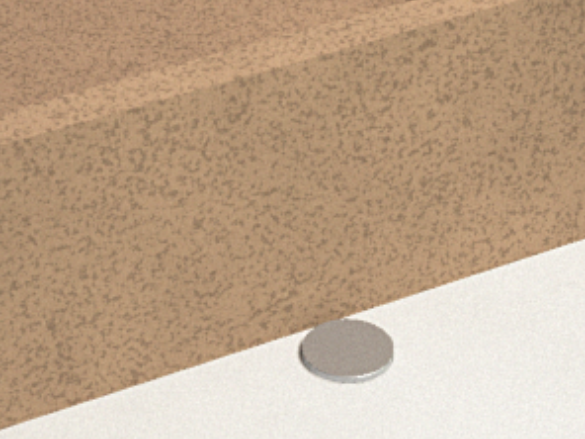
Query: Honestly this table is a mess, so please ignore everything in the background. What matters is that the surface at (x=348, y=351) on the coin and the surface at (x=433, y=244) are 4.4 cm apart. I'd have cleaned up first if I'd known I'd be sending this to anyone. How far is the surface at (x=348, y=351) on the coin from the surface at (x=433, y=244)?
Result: 4.4 cm
